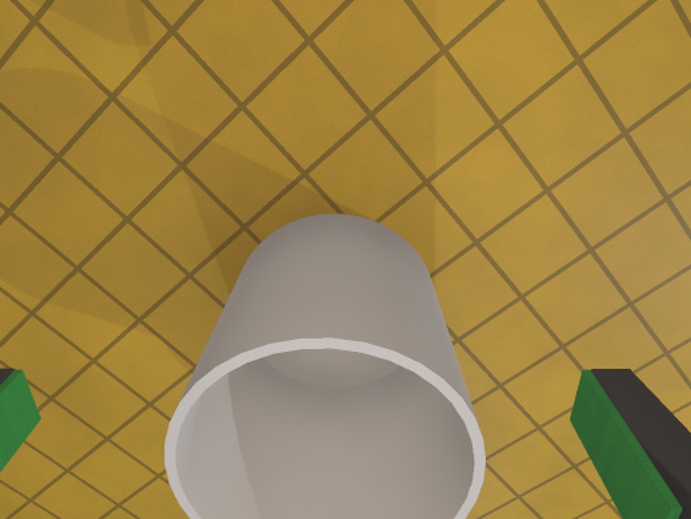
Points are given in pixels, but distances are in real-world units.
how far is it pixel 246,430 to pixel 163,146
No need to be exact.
11 centimetres
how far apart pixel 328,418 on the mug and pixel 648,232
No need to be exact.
15 centimetres
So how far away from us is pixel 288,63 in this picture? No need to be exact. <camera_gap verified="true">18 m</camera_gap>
About 18 centimetres, going by the photo. Is 18 m a typo?
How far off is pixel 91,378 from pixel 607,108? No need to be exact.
25 centimetres
